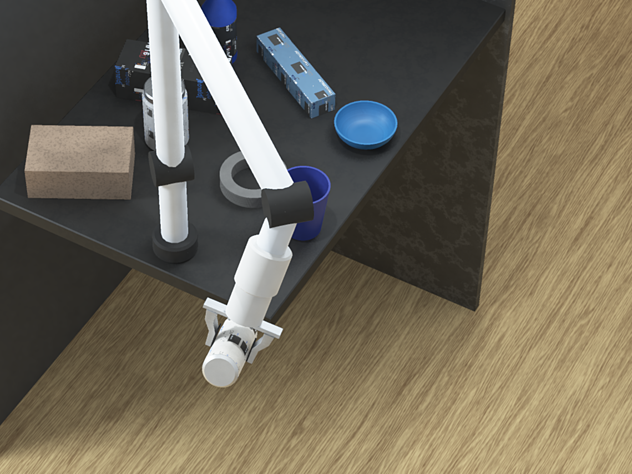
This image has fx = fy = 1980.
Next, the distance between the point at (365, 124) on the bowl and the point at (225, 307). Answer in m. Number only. 0.71
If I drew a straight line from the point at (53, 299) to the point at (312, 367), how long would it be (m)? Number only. 0.56
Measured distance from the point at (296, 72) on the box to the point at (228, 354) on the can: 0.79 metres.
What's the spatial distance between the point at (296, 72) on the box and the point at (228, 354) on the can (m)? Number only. 0.79
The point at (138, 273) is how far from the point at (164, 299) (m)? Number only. 0.09
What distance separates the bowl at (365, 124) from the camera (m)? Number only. 3.32
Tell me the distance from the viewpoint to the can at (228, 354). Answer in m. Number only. 2.7
